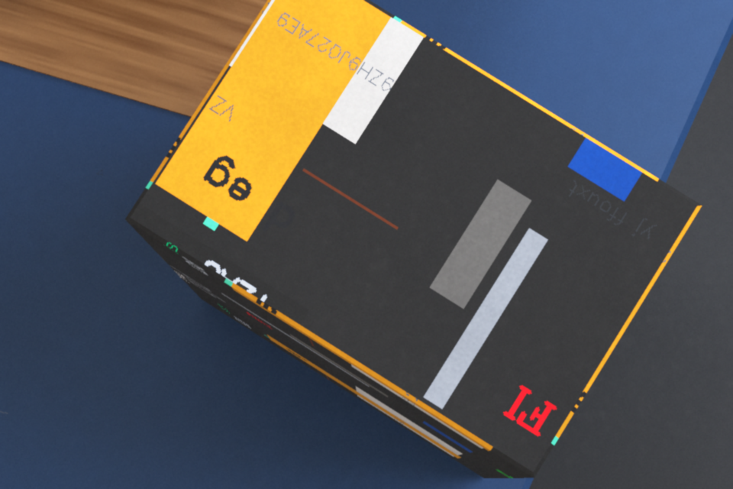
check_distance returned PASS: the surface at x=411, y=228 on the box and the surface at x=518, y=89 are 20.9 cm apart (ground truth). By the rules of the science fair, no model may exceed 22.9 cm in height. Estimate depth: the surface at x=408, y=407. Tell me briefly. 46.2 cm.
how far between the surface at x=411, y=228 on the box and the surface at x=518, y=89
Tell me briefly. Straight line: 20.9 cm.
